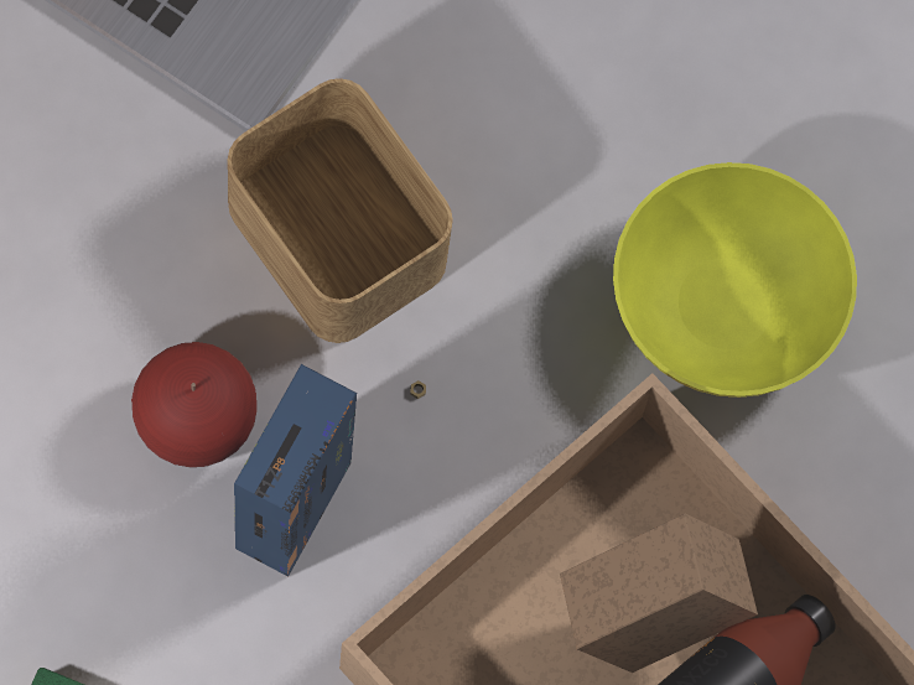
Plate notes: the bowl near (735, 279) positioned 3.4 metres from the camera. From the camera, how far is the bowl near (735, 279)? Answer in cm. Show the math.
Depth: about 340.0 cm (your figure)
There's nothing to calculate: the depth is 340.0 cm.
